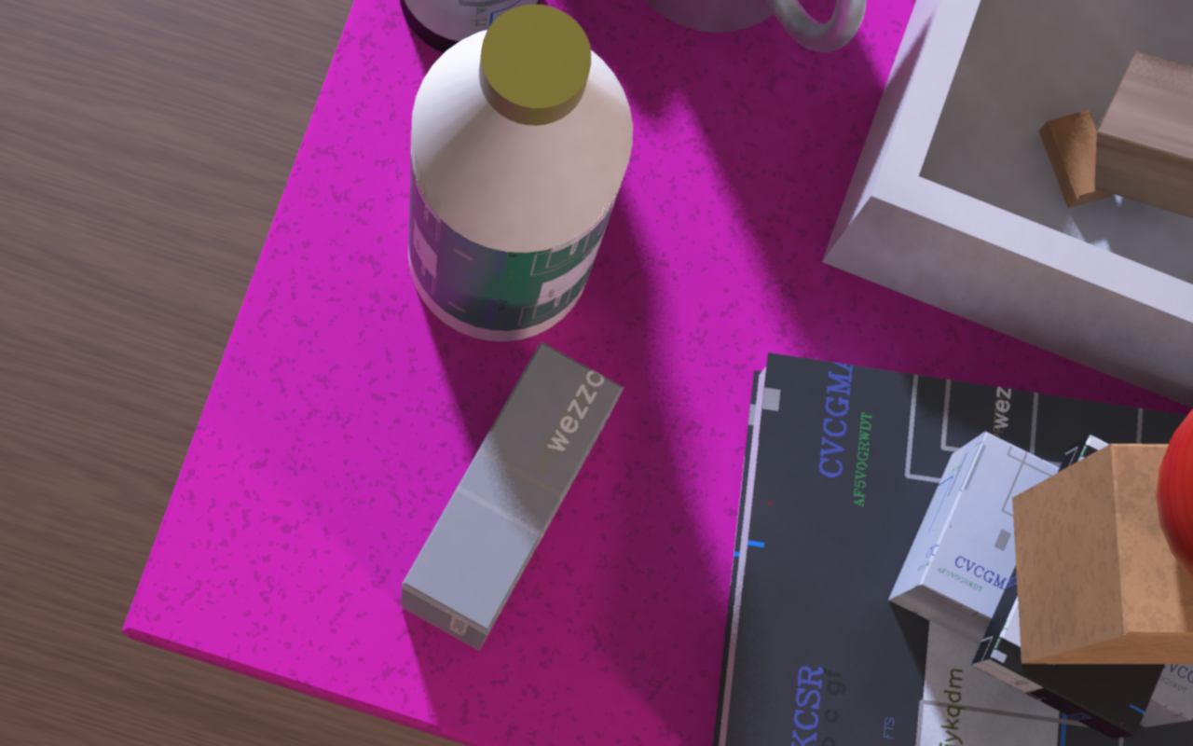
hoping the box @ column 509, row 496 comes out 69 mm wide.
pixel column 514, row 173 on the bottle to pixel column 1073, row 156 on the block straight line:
257 mm
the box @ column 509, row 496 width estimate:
31 mm
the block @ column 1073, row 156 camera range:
709 mm
